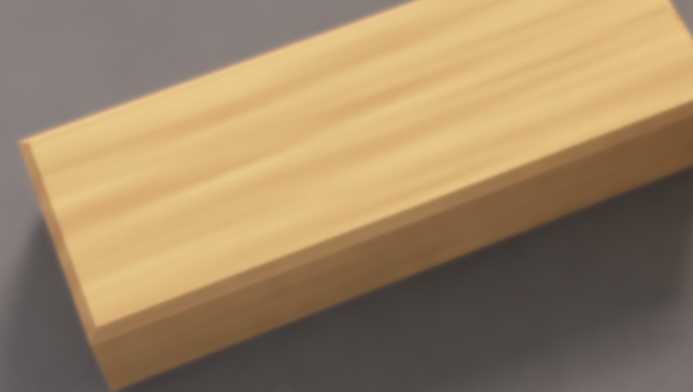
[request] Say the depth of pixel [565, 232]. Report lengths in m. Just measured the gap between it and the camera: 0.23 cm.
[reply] Roughly 0.23 m. The 0.23 cm figure must have the wrong number or unit.
